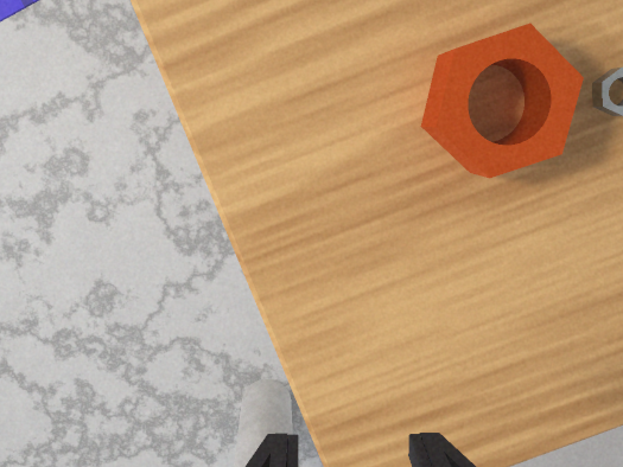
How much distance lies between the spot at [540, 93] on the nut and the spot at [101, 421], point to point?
113cm

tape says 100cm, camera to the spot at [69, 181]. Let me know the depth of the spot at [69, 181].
100cm

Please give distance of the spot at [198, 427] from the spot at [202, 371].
10.1cm

